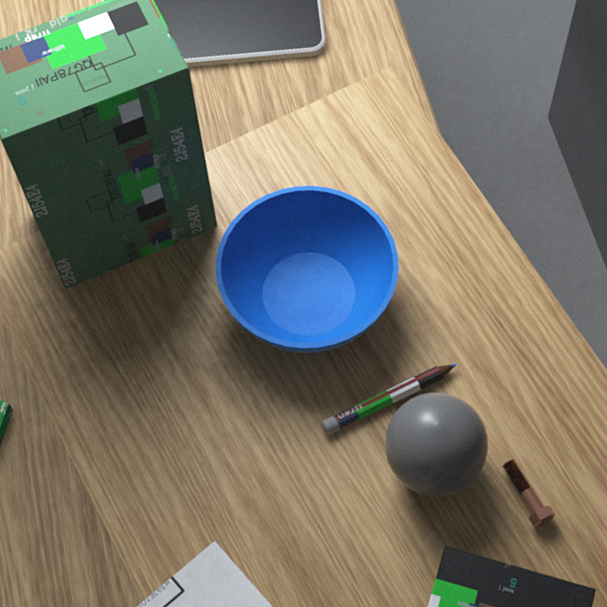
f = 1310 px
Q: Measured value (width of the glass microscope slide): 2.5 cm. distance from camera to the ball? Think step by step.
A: Physical size ≈ 5.5 cm
Endpoints: (390, 467), (482, 421)
Size in the image = √((482 - 390)² + (467 - 421)²) = 103 px
Depth = focal length · physical size / size in the image = 1310 · 5.5 / 103 = 70.0 cm
